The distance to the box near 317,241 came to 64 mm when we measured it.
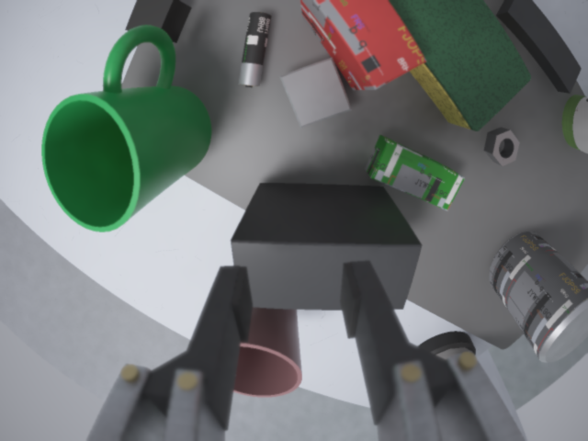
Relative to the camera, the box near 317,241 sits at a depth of 64 mm.
